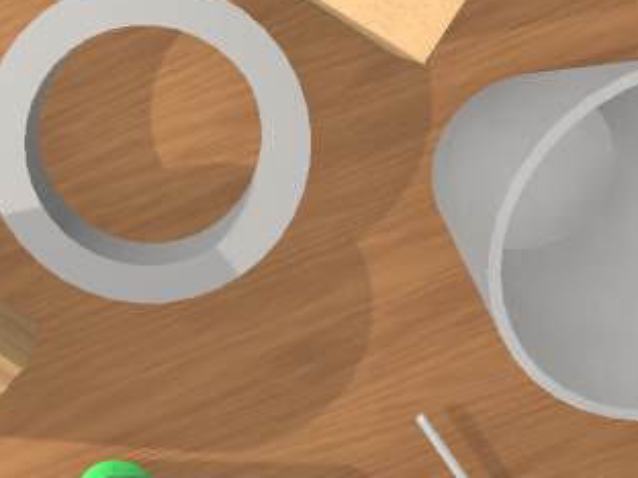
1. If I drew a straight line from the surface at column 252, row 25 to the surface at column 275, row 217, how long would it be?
Approximately 6 cm.
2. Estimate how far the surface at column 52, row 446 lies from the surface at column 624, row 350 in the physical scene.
Approximately 20.2 cm.
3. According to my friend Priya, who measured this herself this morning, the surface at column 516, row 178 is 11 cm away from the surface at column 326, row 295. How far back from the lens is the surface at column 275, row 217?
Approximately 24.1 cm.
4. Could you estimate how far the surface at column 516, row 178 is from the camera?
Approximately 18 cm.
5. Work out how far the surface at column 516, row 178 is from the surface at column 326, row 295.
11 cm.
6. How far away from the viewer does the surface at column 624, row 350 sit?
Approximately 22.6 cm.
